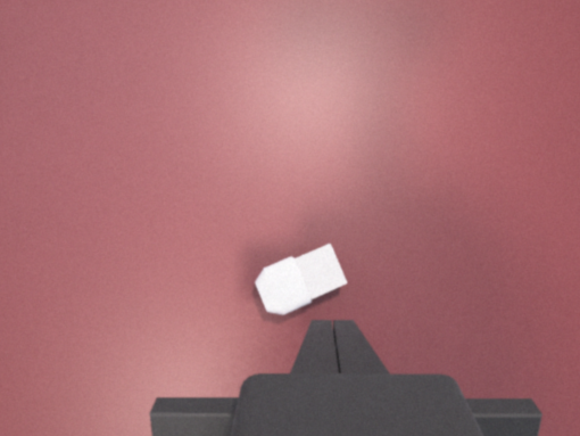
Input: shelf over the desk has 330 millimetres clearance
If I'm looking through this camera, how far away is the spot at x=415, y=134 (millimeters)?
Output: Its depth is about 225 millimetres.
